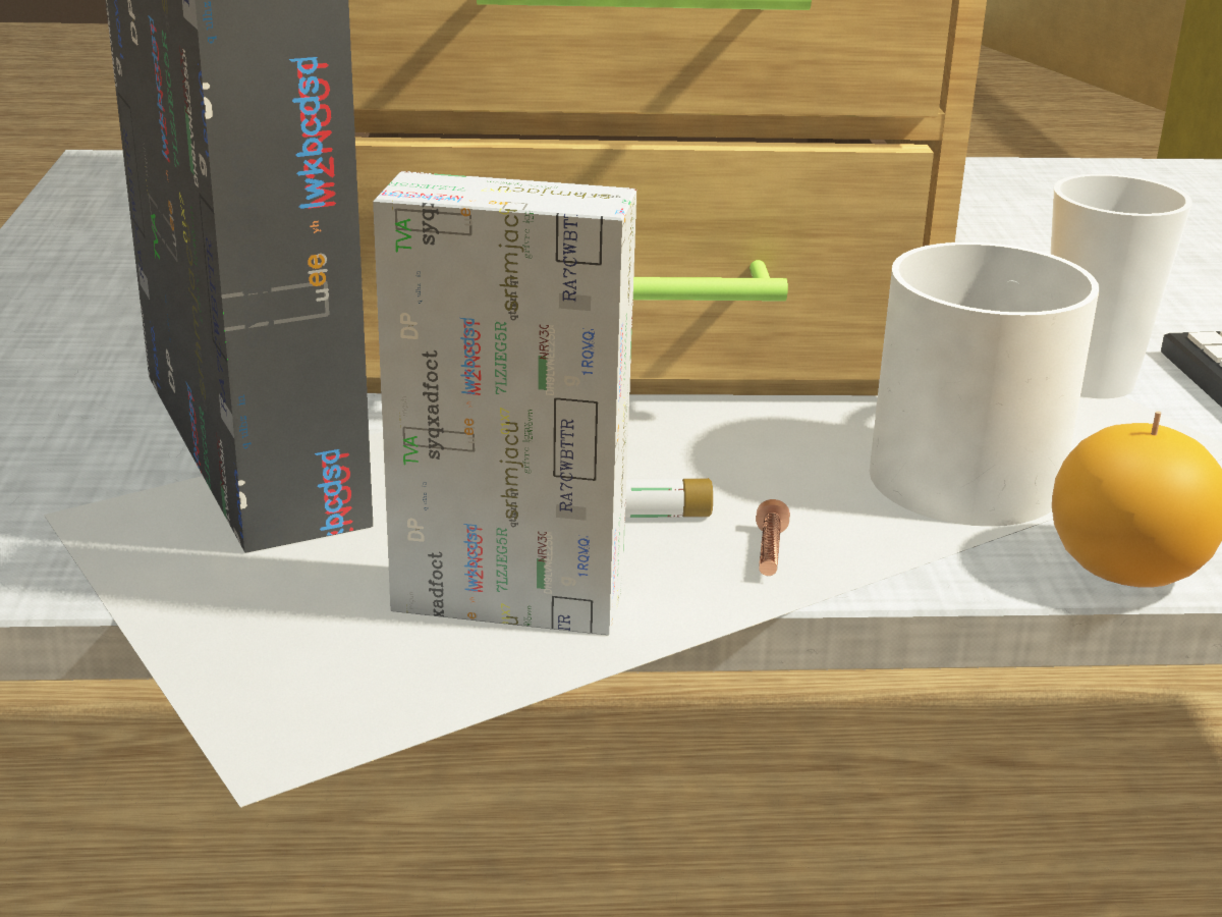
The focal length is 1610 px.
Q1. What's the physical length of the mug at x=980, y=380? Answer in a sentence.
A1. I'd put the mug at x=980, y=380 at 0.137 m.

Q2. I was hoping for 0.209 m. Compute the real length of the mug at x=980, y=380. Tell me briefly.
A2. Roughly 0.137 m.

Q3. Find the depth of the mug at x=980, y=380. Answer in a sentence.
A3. It's roughly 0.7 m from the lens.

